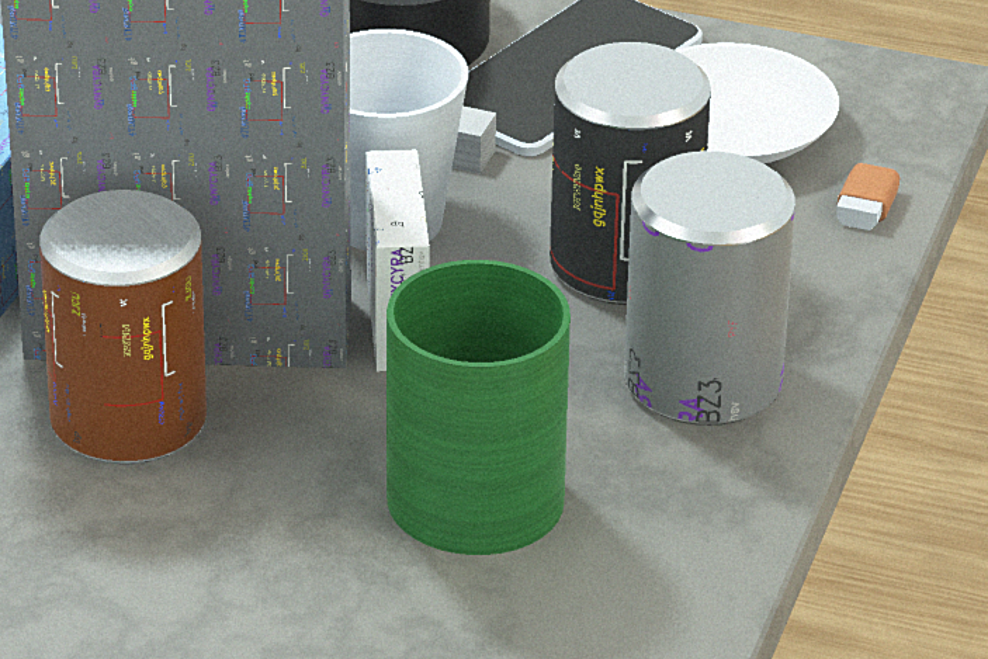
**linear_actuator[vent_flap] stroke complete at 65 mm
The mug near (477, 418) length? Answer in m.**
0.13 meters

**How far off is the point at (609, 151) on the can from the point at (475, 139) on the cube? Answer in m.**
0.15 meters

